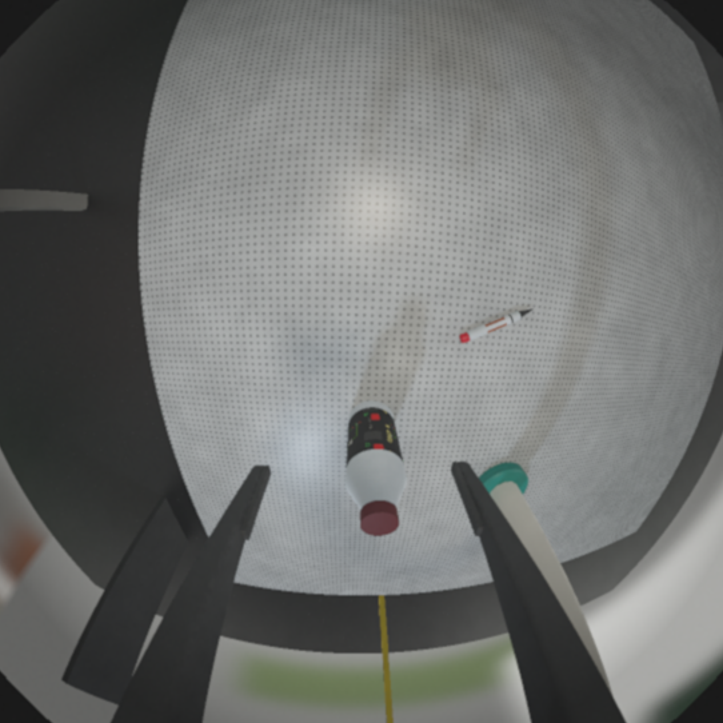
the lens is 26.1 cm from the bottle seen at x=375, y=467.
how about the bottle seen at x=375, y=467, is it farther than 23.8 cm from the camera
yes
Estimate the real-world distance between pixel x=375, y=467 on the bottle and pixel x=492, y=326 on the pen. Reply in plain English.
From pixel x=375, y=467 on the bottle to pixel x=492, y=326 on the pen it is 22 cm.
